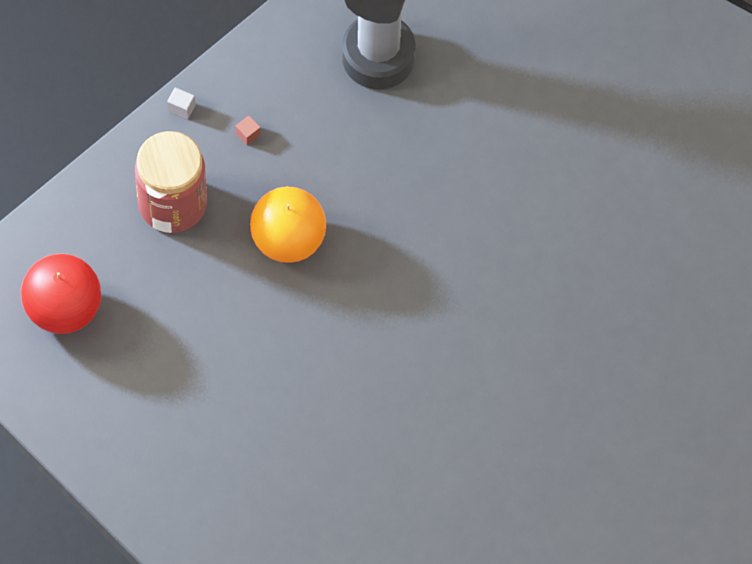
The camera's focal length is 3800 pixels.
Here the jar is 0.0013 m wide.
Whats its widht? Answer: I think there's been a mix-up: it looks like 0.07 m, not 0.0013 m.
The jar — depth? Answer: It's roughly 3.86 m from the lens.
